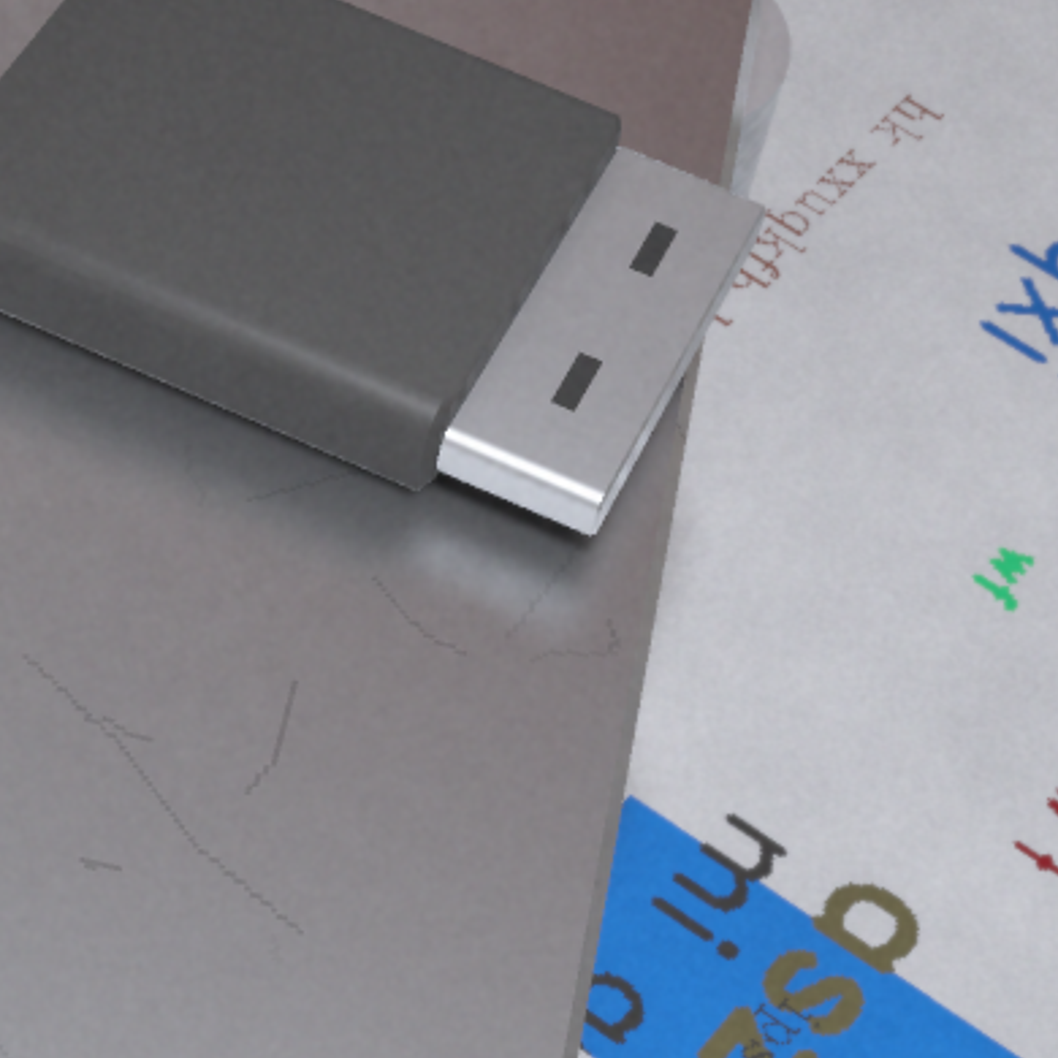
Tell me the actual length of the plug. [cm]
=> 5.3 cm.
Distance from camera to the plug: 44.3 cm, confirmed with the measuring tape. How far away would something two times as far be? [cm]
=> 88.6 cm.
